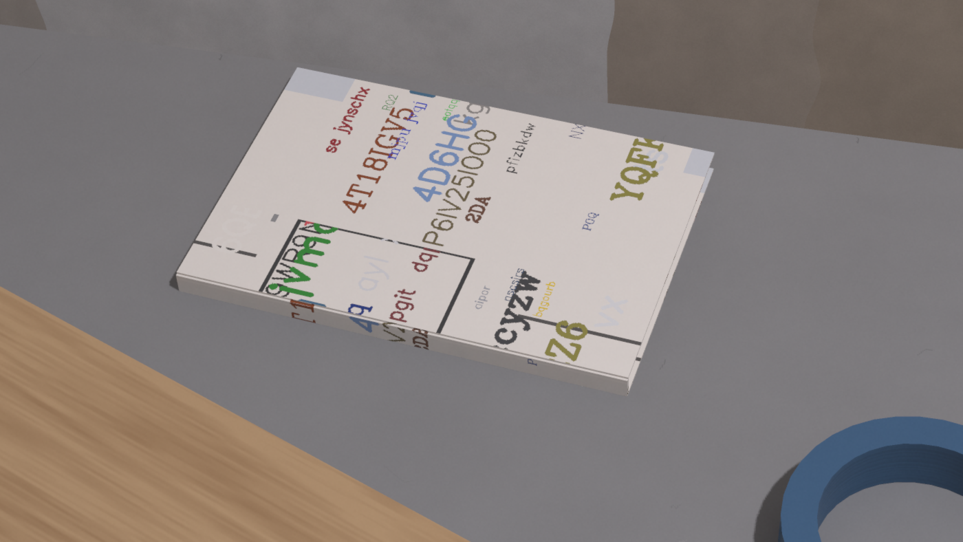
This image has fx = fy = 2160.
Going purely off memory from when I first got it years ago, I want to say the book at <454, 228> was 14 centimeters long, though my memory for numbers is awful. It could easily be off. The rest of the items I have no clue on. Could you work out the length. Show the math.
Distance ≈ 92.9 cm
Endpoints: (235, 172), (673, 275)
Span in pixels = √((673 − 235)² + (275 − 172)²) = 450 px
Physical span = distance × span in pixels / focal length = 92.9 × 450 / 2160 = 19.4 cm
